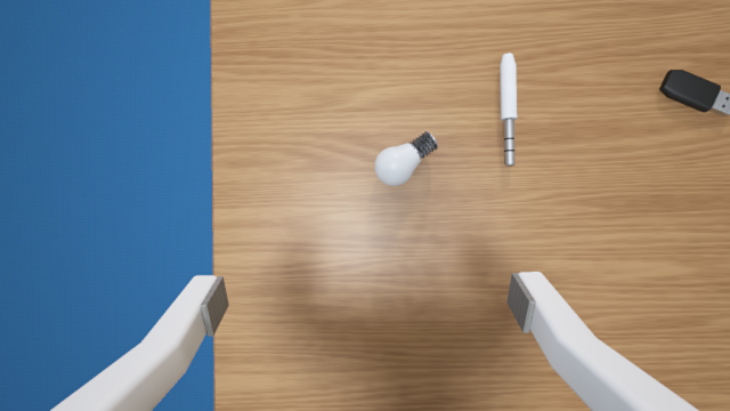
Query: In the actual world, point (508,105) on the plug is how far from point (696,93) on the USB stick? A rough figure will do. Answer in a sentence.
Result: It's about 4 inches.
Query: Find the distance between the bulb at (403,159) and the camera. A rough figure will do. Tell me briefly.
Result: 9 inches from the camera.
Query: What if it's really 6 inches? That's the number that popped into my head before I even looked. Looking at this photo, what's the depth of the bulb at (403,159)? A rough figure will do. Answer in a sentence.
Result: The bulb at (403,159) sits about 9 inches away.
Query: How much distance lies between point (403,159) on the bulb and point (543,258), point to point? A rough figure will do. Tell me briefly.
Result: Estimated: 4 inches.
